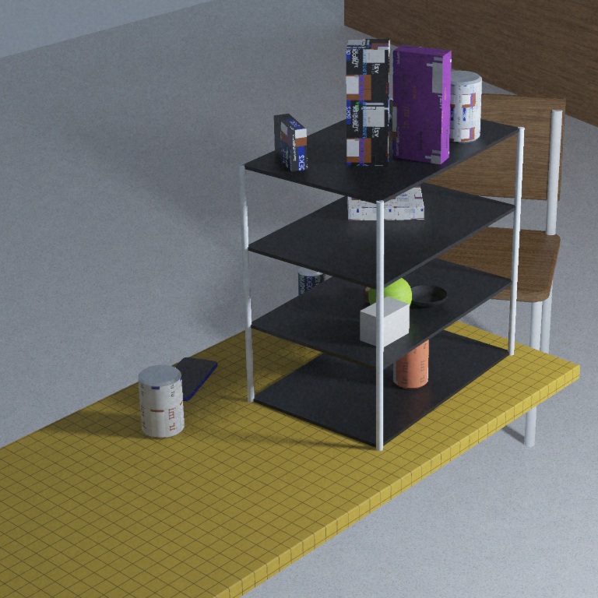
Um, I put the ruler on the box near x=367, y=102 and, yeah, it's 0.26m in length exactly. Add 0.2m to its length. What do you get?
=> It works out to 0.46m.
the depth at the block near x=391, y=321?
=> 3.22m.
